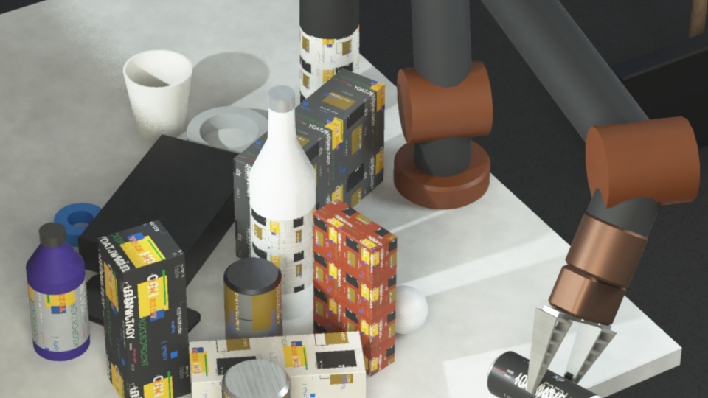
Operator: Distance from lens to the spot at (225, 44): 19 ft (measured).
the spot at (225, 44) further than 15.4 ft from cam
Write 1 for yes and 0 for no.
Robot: 1
